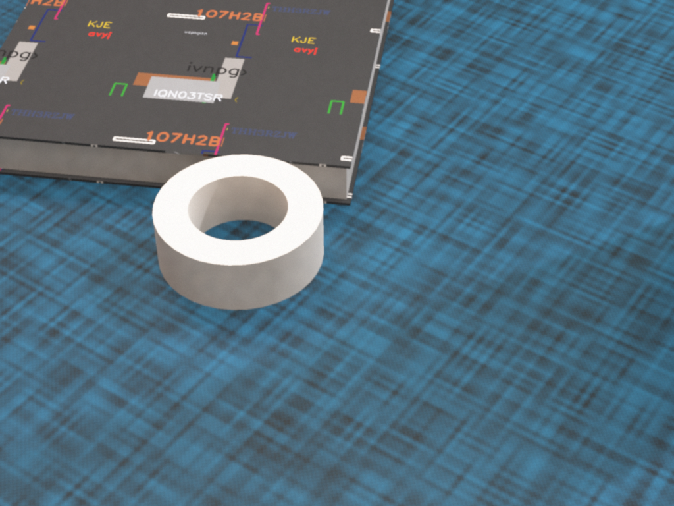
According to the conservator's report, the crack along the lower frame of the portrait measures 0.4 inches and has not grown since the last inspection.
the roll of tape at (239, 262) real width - 2 inches
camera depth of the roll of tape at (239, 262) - 16.2 inches
